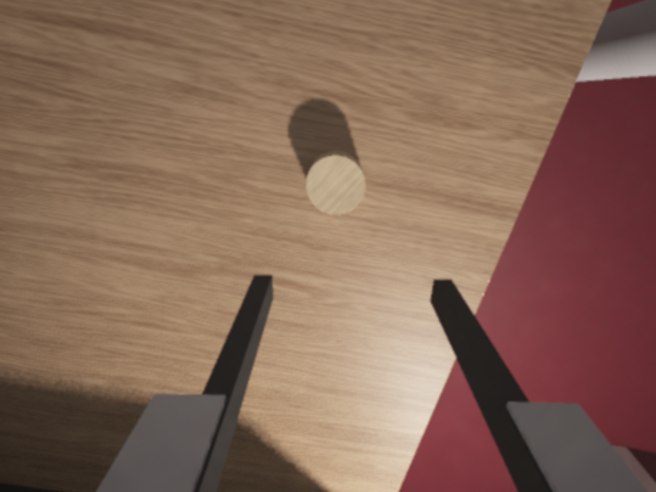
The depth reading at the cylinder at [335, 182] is 34.3 cm.
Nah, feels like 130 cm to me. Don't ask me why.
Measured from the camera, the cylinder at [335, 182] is 34.3 cm away.
